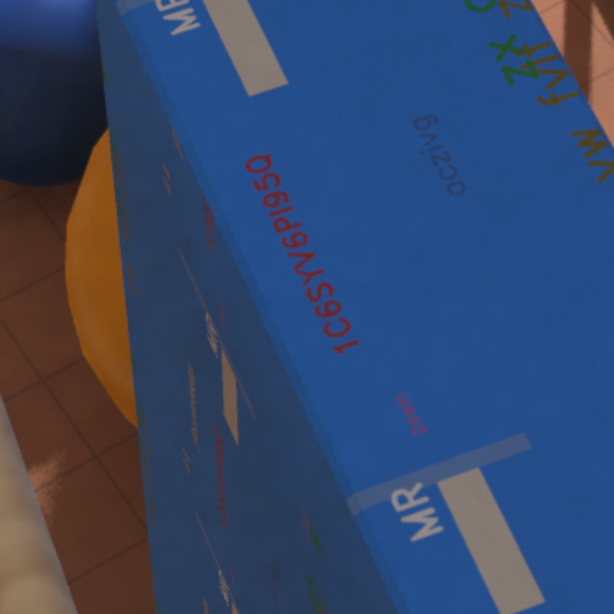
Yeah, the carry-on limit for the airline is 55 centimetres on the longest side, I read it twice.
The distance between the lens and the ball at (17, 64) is 43 centimetres.
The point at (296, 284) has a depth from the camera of 25 centimetres.
